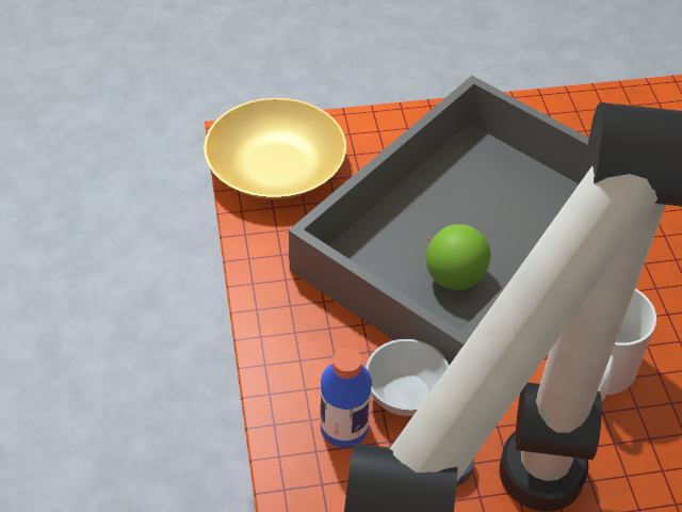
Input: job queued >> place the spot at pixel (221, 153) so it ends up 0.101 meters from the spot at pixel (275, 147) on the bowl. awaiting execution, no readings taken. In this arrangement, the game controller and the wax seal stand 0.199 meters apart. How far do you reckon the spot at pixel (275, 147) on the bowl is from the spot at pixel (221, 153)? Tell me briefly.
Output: Estimated: 0.078 meters.
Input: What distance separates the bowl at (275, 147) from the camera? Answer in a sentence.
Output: It's about 1.559 meters away.
